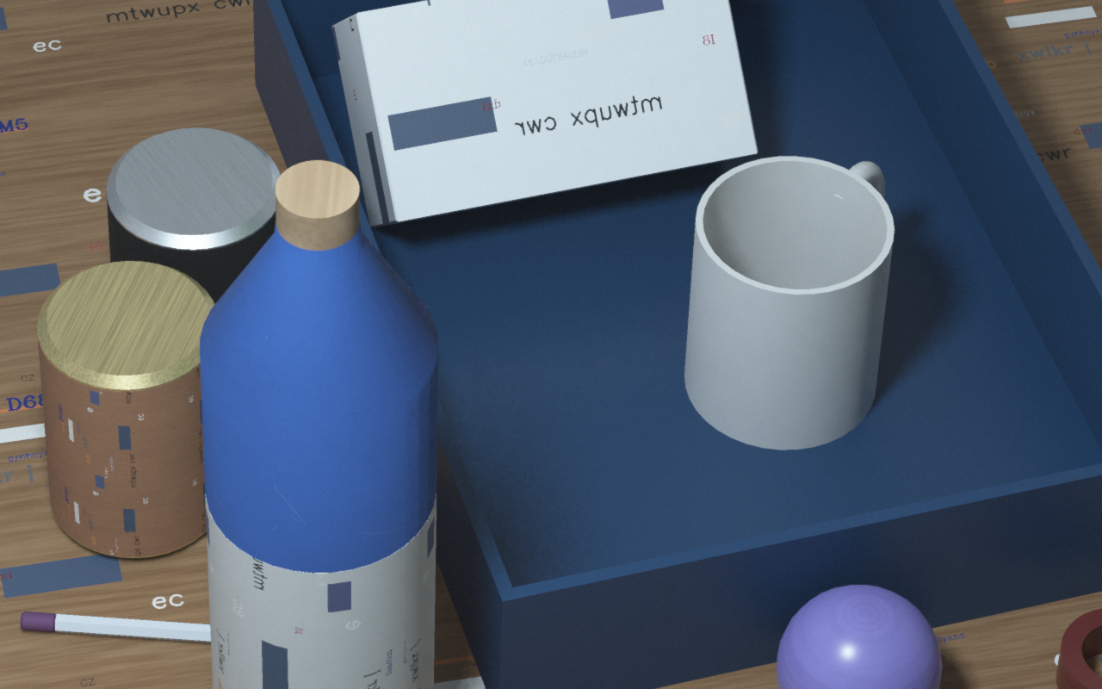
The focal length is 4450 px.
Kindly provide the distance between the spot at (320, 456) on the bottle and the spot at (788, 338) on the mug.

Estimated: 32 centimeters.

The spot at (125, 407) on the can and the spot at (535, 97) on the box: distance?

I'd say 27 centimeters.

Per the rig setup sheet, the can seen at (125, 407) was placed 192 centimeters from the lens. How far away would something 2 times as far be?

It works out to 384 centimeters.

